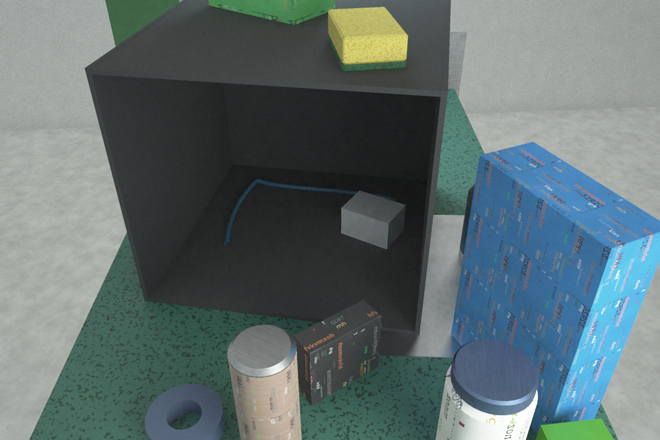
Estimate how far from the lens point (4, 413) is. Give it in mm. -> 1605
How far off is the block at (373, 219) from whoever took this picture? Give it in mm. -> 737
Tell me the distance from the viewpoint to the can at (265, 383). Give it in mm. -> 432
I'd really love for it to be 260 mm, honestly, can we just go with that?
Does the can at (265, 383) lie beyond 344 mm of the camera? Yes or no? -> Yes
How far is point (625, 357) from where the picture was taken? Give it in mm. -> 1753
